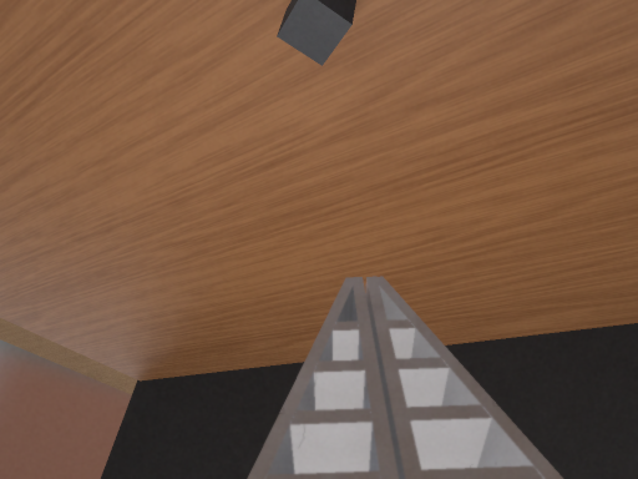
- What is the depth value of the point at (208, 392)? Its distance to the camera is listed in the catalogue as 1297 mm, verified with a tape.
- 1297 mm
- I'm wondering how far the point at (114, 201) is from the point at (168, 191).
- 109 mm
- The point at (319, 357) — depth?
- 98 mm
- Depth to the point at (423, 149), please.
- 549 mm
